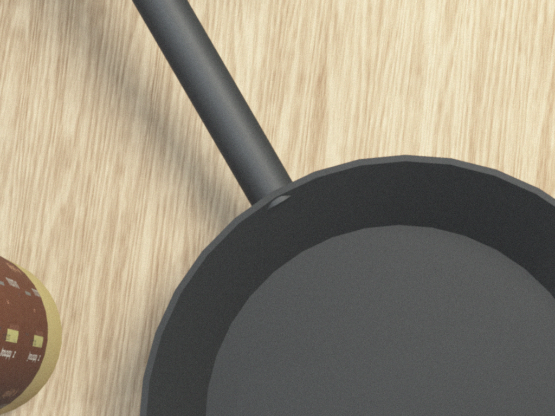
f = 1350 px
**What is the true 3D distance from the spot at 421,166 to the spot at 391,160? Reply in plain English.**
Around 0.014 m.

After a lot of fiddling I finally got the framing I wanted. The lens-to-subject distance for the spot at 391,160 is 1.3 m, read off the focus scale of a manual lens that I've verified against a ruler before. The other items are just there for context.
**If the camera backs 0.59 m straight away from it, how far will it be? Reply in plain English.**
Going by the figure you gave, it's 1.89 m.

